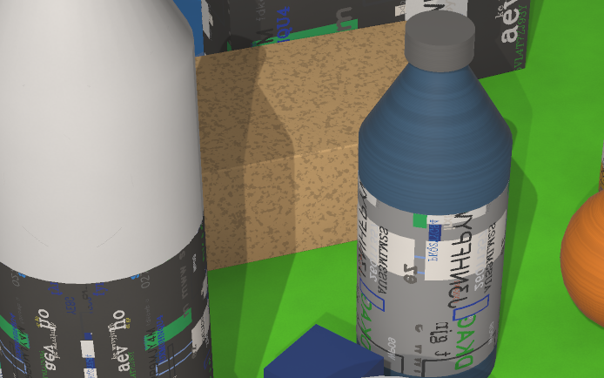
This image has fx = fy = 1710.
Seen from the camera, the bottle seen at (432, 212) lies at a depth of 75 cm.
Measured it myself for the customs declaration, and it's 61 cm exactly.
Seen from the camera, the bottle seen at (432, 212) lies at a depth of 61 cm.
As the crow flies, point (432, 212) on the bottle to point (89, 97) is 17 cm.
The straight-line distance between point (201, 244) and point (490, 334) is 16 cm.
